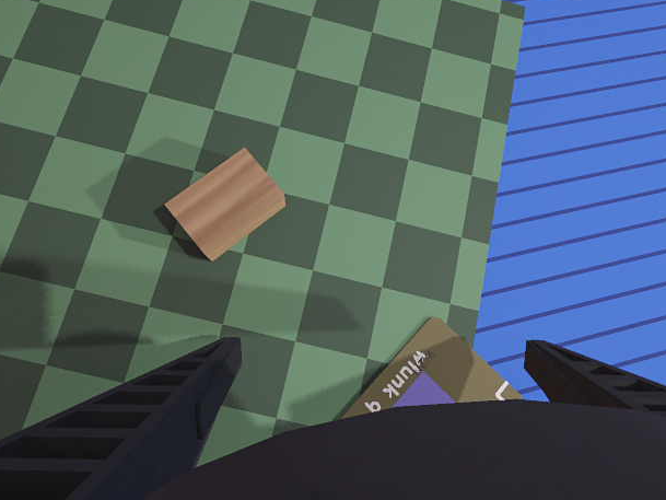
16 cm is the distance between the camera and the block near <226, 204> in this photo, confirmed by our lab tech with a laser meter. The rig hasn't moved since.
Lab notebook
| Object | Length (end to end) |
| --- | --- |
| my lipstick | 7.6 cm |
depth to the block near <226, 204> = 16 cm
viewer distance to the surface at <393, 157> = 18.6 cm
